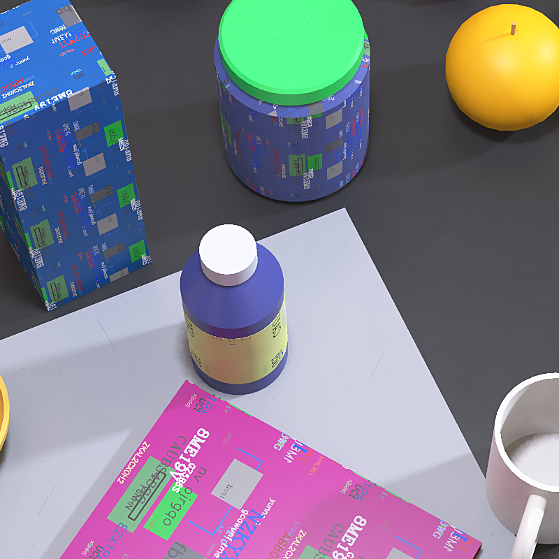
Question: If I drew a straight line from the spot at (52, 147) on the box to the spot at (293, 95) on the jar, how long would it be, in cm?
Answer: 14.5 centimetres

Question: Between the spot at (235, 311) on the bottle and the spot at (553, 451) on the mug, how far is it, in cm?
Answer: 20.2 centimetres

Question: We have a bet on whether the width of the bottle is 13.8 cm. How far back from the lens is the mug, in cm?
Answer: 107.5 centimetres

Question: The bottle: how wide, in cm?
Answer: 5.4 centimetres

